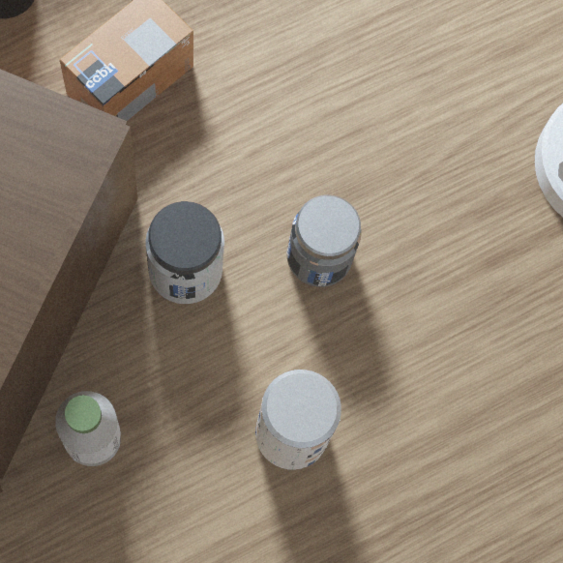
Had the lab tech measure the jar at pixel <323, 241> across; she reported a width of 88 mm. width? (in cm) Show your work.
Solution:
Actual span ≈ 8.8 cm (from the question)
There's nothing to calculate: the width is 8.8 cm.
